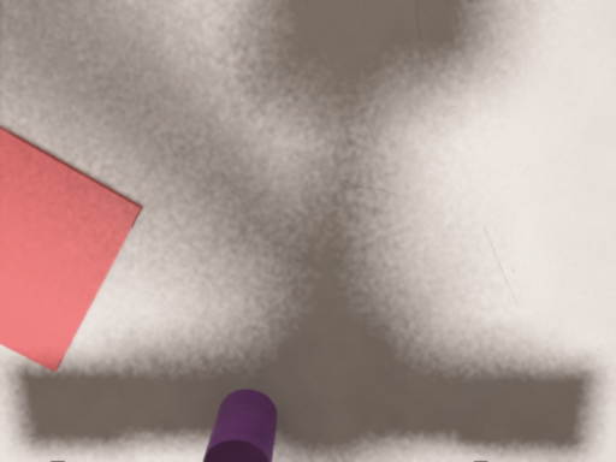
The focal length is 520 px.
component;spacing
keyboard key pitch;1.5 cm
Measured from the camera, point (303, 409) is 14.4 cm away.
